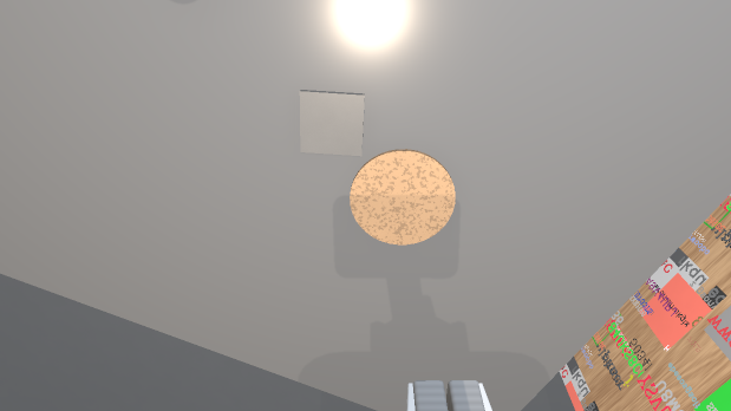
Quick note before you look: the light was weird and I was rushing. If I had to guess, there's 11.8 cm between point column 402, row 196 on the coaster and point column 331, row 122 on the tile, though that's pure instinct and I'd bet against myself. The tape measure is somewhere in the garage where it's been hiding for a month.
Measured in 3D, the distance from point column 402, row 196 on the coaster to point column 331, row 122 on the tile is 8.4 cm.
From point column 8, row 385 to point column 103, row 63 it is 156.9 cm.
